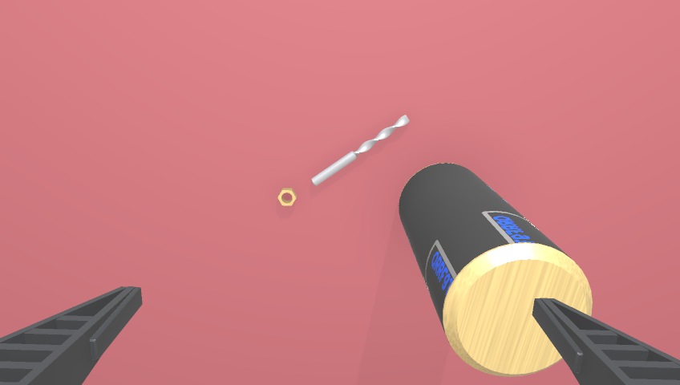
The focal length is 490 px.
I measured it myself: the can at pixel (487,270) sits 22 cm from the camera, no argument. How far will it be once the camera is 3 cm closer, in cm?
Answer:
19 cm
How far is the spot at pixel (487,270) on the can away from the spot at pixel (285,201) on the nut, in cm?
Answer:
21 cm
